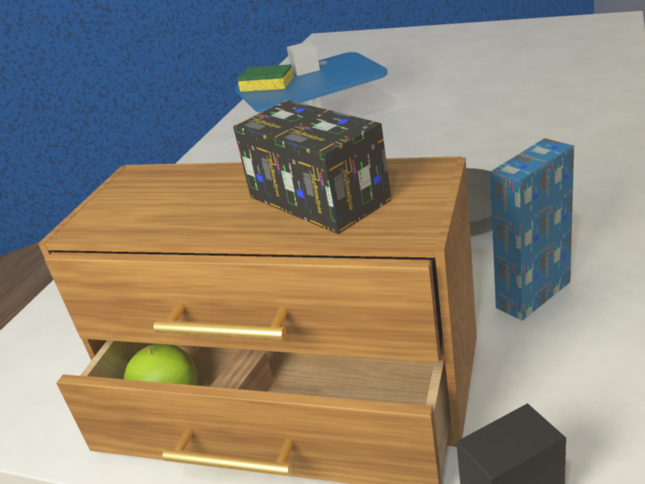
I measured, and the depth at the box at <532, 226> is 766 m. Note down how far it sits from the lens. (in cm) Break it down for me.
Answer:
766 m can't be right, so I'll go by the picture.
Real size ≈ 19.2 cm
Opposite edges: (527, 316), (532, 146)
Apparent size = √((532 − 527)² + (316 − 146)²) = 170 px
Focal length ≈ 700 px
Distance = focal length × real size / apparent size = 700 × 19.2 / 170 = 79.1 cm
